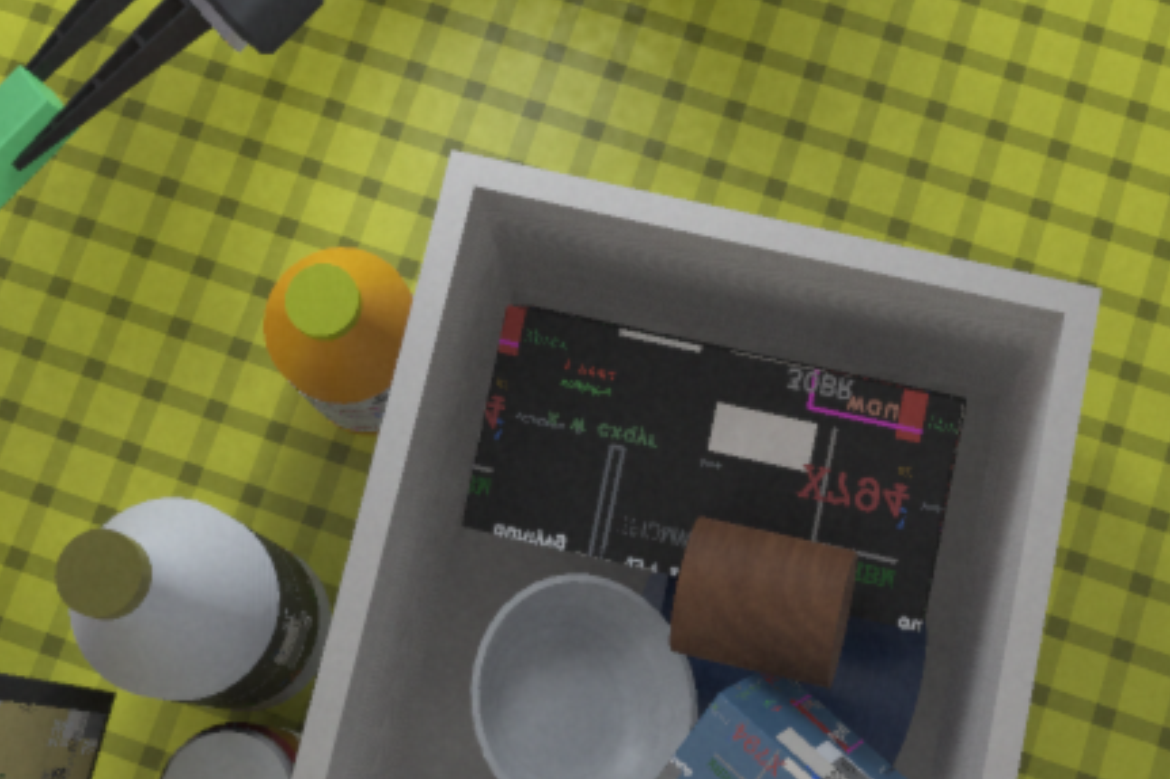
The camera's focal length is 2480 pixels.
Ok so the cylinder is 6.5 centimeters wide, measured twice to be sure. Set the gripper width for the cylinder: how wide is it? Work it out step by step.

True size: about 6.5 cm (as stated)
So the width is 6.5 cm.
